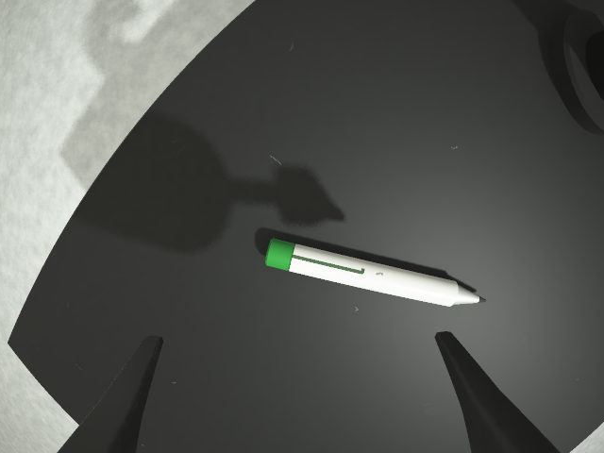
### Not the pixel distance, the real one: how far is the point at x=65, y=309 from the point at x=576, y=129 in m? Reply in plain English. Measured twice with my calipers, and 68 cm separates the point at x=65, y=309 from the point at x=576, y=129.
Taking depth into account, the point at x=65, y=309 and the point at x=576, y=129 are 0.68 meters apart.

